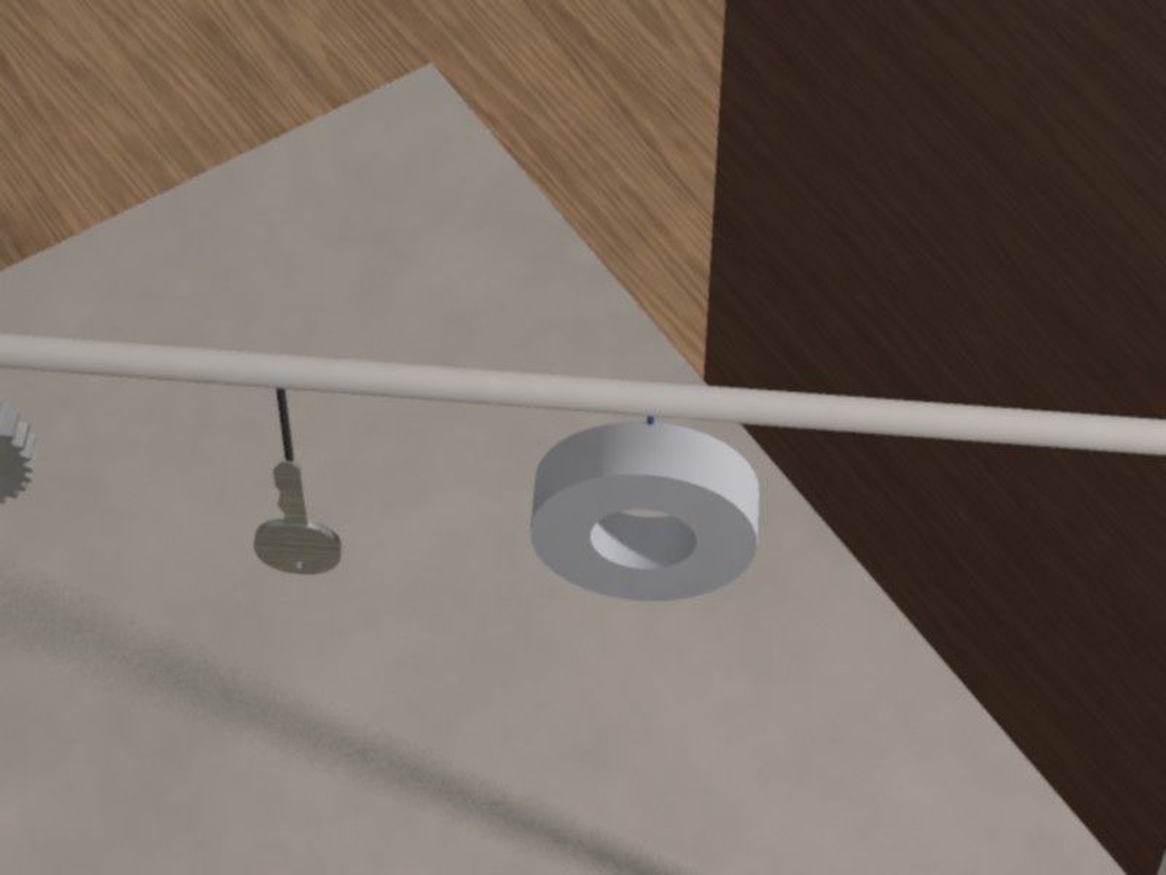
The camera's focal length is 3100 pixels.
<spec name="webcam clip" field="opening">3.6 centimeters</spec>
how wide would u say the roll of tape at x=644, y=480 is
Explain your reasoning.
Depth: about 92.3 cm
Endpoints: (533, 506), (757, 516)
Size in the image = sqrt((757 - 533)^2 + (516 - 506)^2) = 224 px
Actual size = depth * size in the image / focal length = 92.3 * 224 / 3100 = 6.7 cm
